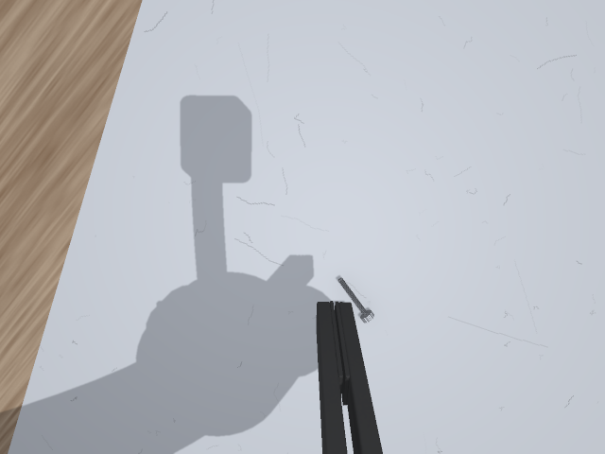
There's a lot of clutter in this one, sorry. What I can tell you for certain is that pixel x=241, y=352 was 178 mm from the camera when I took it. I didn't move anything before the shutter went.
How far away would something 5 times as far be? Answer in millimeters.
890
